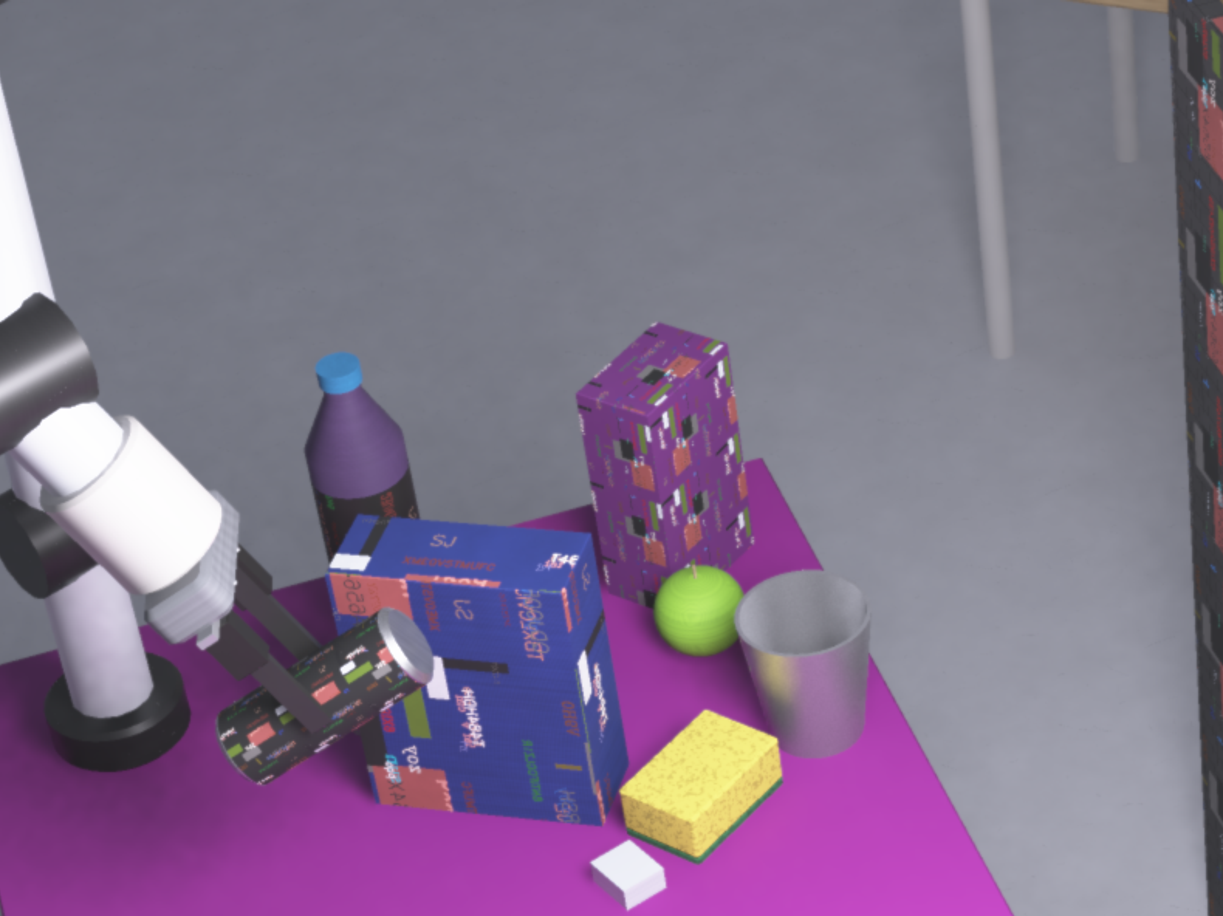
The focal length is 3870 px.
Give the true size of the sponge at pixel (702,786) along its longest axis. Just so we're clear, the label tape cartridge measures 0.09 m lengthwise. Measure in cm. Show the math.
Distance ≈ 250.9 cm
Endpoints: (646, 840), (757, 731)
Size in the image = sqrt((757 - 646)^2 + (840 - 731)^2) = 156 px
Actual size = distance * size in the image / focal length = 250.9 * 156 / 3870 = 10.1 cm
